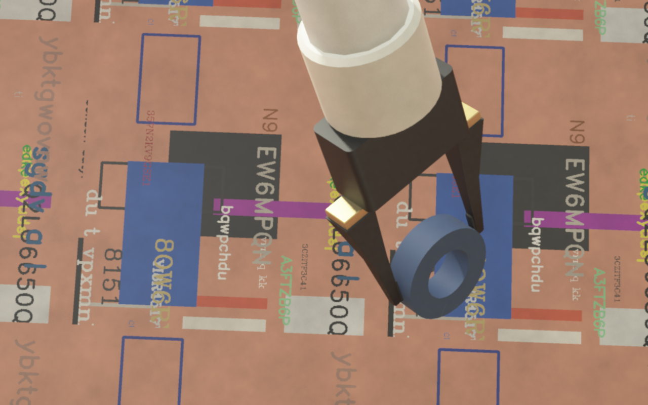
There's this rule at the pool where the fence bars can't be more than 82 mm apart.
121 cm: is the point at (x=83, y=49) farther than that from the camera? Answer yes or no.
yes
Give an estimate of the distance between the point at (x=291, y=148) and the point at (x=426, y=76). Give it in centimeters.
I get 103.4 cm.
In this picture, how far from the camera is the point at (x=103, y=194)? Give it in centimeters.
Around 177.1 cm.
